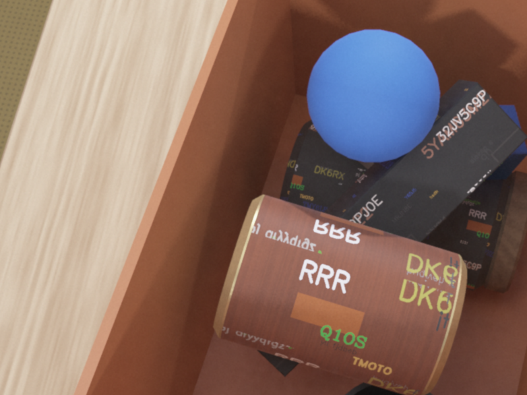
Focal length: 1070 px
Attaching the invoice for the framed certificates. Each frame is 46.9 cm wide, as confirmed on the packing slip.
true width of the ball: 6.5 cm
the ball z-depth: 50.8 cm
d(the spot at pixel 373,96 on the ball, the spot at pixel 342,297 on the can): 9.6 cm
